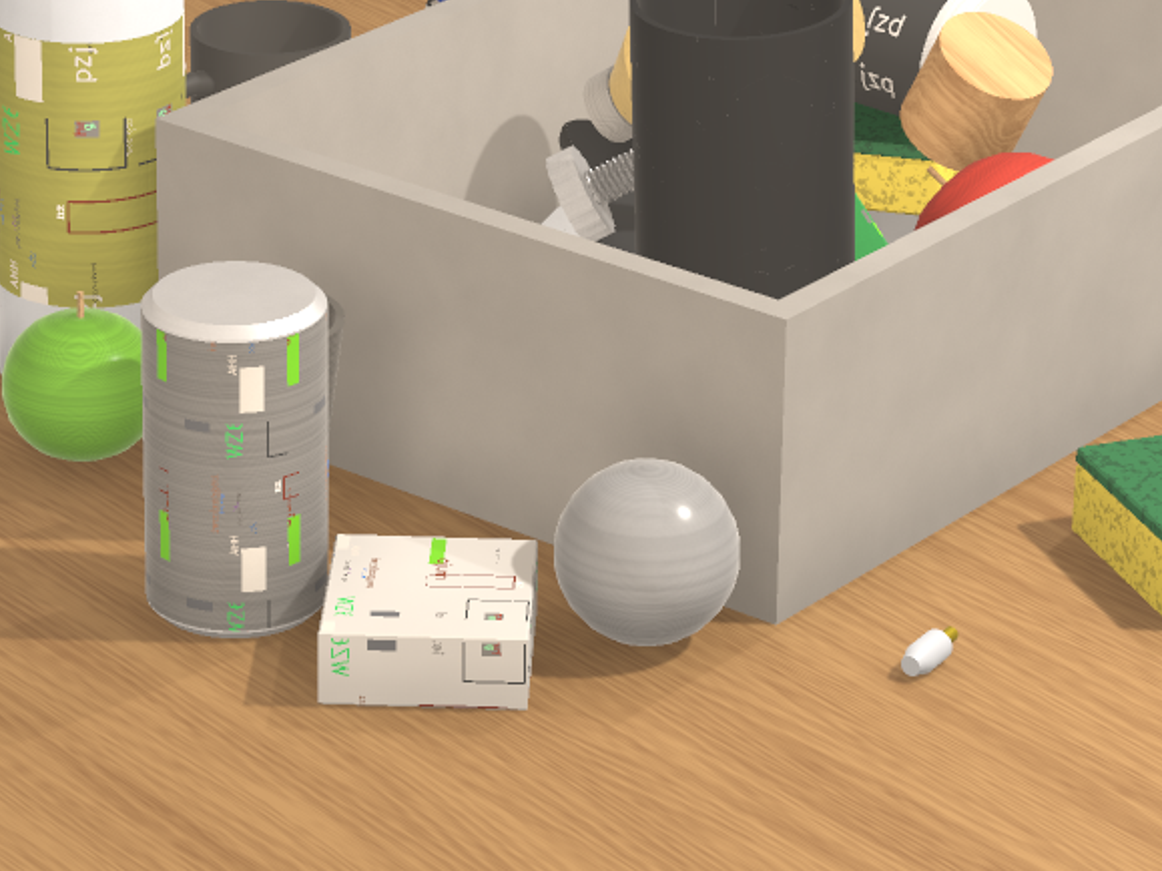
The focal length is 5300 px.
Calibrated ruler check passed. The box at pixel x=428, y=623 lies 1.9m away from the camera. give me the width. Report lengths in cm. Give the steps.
Depth = 190.0 cm (your figure)
Edges: (322, 618), (535, 625)
Size in pixels = √((535 − 322)² + (625 − 618)²) = 213 px
True size = depth × size in pixels / focal length = 190.0 × 213 / 5300 = 7.6 cm
